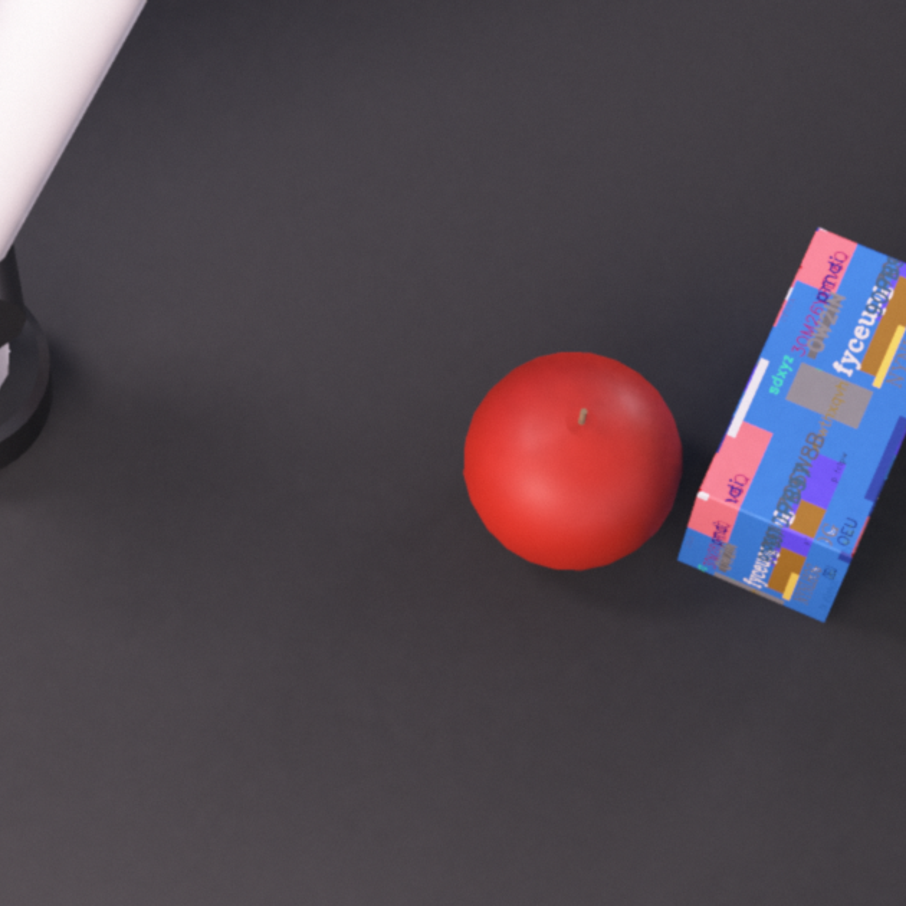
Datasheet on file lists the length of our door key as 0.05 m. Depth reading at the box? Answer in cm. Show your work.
Actual size ~ 13.9 cm
Edges: (747, 588), (890, 258)
Size in the image = sqrt((890 - 747)**2 + (588 - 258)**2) = 360 px
Focal length ~ 3830 px
Depth = focal length * actual size / size in the image = 3830 * 13.9 / 360 = 147.9 cm
